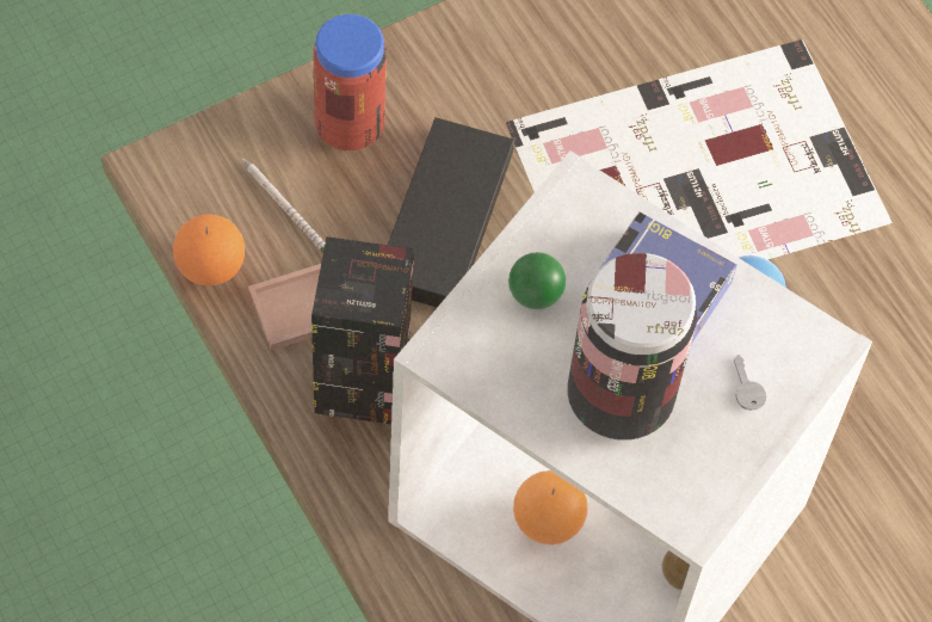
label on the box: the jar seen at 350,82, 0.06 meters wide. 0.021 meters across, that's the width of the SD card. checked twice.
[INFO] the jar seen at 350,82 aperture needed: 0.06 meters.
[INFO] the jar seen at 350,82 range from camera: 2.1 meters.
